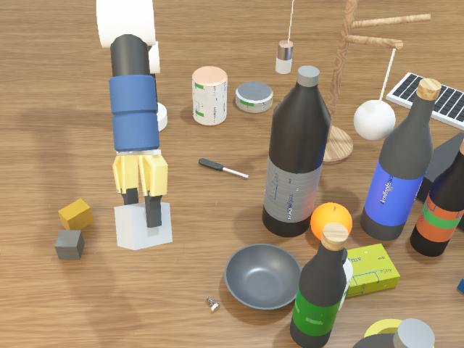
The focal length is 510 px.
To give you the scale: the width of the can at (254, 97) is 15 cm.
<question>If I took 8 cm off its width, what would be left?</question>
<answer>7 cm</answer>
